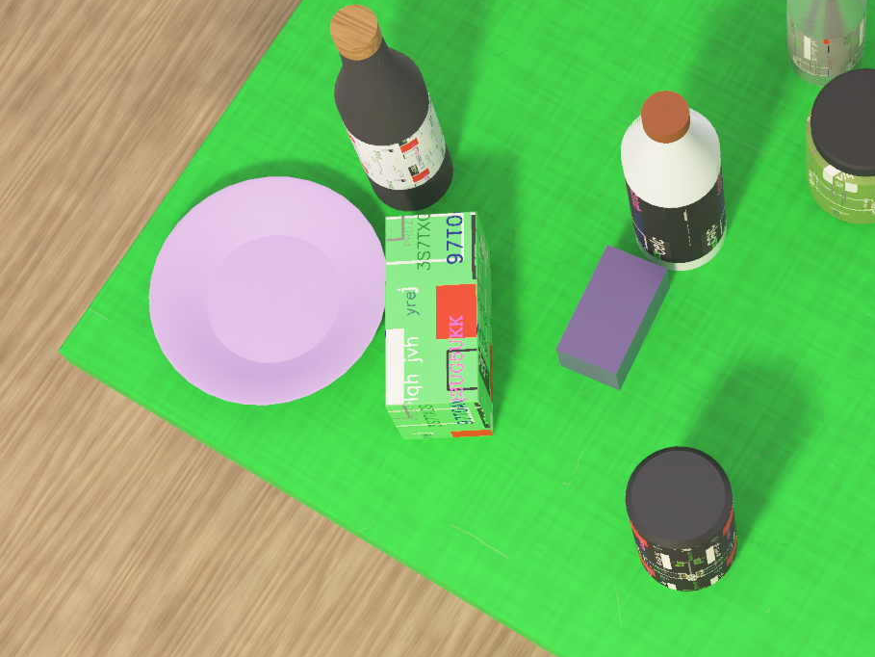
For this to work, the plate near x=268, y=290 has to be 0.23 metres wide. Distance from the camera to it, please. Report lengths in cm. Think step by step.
Physical span ≈ 16.6 cm
Edges: (149, 290), (384, 290)
Apparent span = 384 - 149 = 235 px
Focal length ≈ 2390 px
Depth = focal length × physical span / apparent span = 2390 × 16.6 / 235 = 168.8 cm
